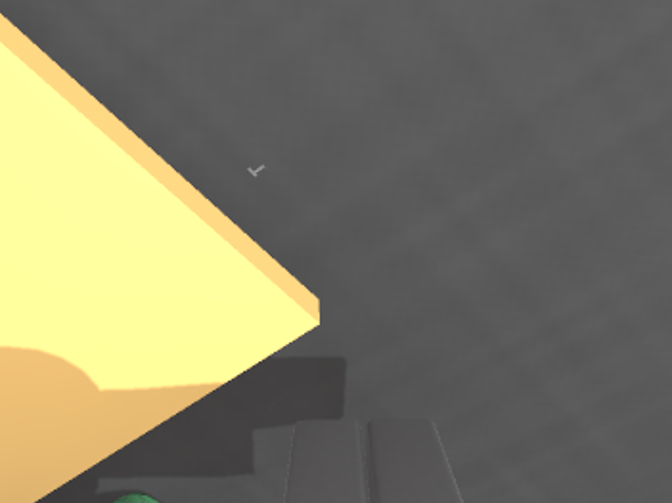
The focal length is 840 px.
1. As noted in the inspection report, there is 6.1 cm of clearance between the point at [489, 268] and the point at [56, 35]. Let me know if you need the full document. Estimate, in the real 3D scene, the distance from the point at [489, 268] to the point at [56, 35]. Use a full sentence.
From the point at [489, 268] to the point at [56, 35] it is 6.1 cm.
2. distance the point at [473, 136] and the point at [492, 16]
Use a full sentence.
In the real scene, the point at [473, 136] and the point at [492, 16] are separated by 1.5 cm, point to point.
